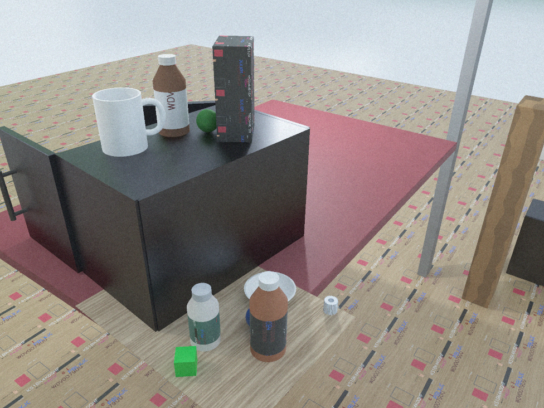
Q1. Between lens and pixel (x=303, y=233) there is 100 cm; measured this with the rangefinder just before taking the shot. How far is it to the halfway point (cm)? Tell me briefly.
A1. That comes to 50 cm.

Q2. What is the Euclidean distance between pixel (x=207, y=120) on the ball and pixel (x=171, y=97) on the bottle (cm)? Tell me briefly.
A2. I get 7.3 cm.

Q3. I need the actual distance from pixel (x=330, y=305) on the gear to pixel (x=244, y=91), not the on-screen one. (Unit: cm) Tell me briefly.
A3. I get 38.7 cm.

